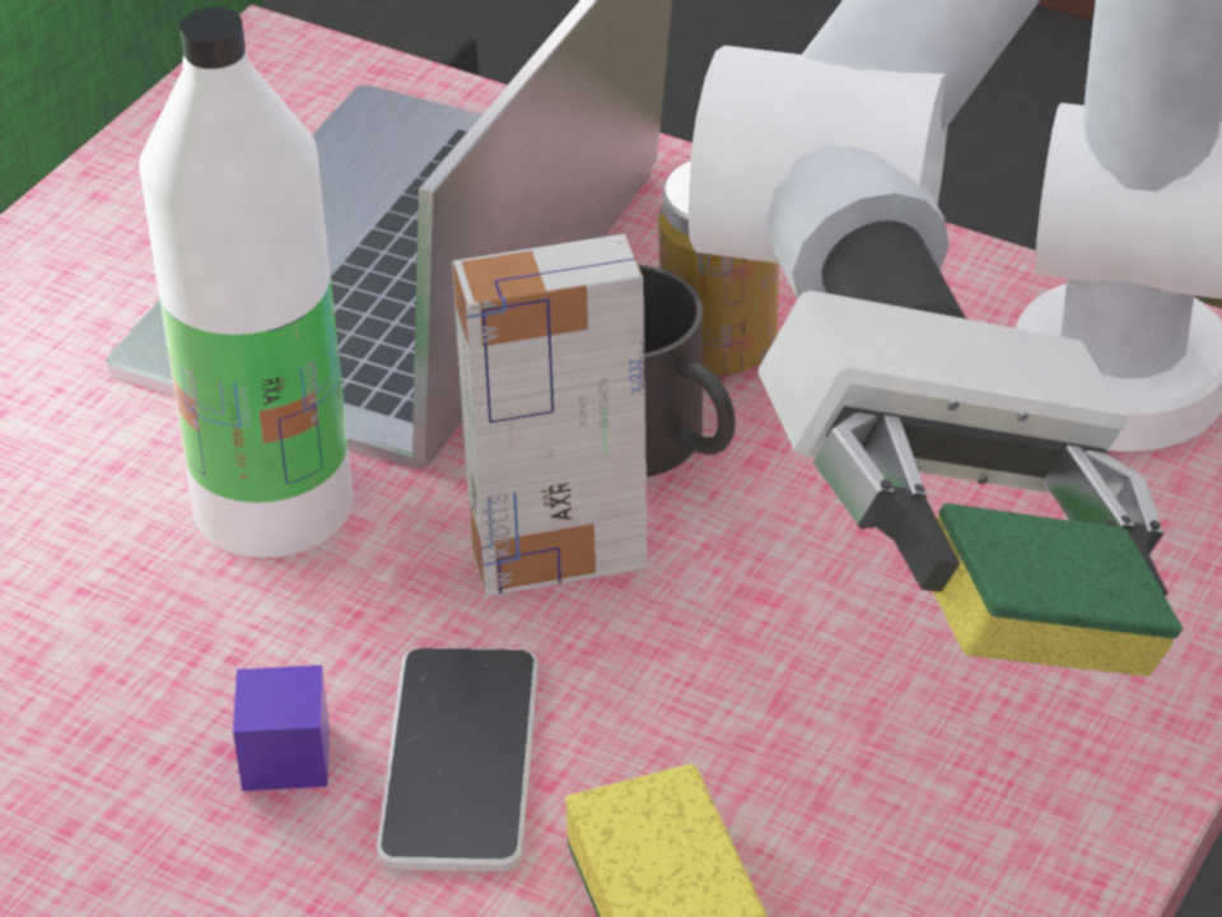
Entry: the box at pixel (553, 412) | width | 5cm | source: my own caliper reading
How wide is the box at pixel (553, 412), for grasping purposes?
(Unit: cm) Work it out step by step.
Physical size: about 5.0 cm (your figure)
There's nothing to calculate: the width is 5.0 cm.
